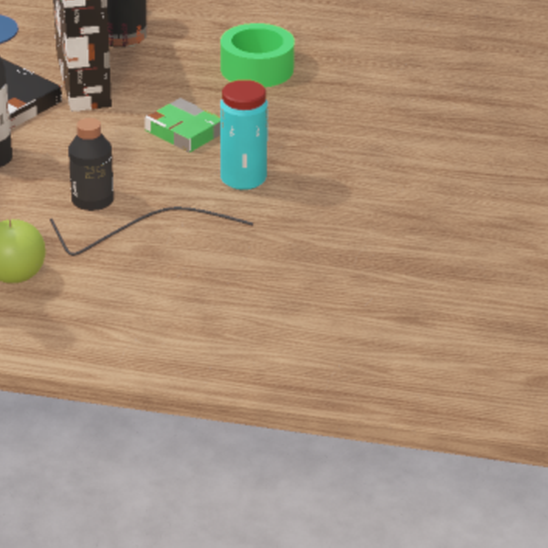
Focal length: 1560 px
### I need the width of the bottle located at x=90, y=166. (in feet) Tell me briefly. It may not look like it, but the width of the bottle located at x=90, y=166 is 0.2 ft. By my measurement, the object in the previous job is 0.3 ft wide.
Using the given value, 0.2 ft.

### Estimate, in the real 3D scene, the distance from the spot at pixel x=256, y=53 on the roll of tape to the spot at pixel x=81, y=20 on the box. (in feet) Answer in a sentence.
It comes to 1 ft.

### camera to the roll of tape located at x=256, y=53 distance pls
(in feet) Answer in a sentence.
That's 8.2 ft.

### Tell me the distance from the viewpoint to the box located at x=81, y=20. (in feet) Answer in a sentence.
That's 7.8 ft.

